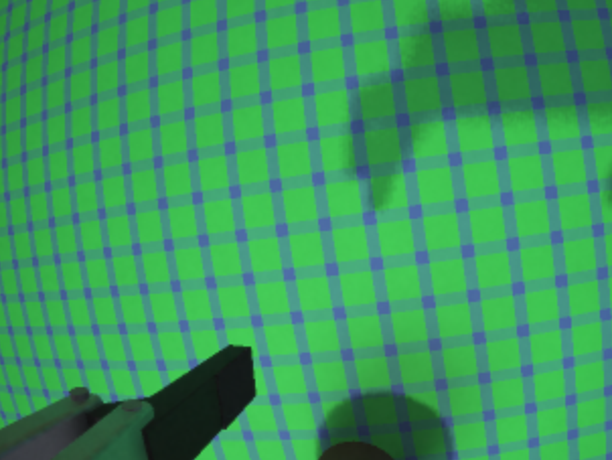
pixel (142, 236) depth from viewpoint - 29.7 centimetres
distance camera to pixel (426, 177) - 25 centimetres
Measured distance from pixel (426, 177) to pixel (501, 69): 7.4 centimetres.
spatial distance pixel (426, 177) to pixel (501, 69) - 7.4 centimetres
